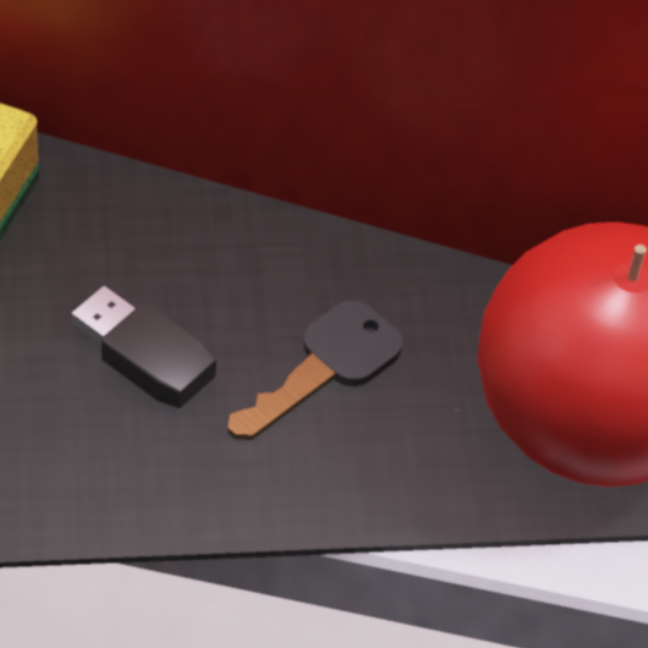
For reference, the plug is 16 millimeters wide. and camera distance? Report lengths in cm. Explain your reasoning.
Actual size ~ 1.6 cm (as stated)
Endpoints: (122, 373), (164, 315)
Size in pixels = sqrt((164 - 122)**2 + (373 - 315)**2) = 72 px
Focal length ~ 2300 px
Depth = focal length * actual size / size in pixels = 2300 * 1.6 / 72 = 51.1 cm
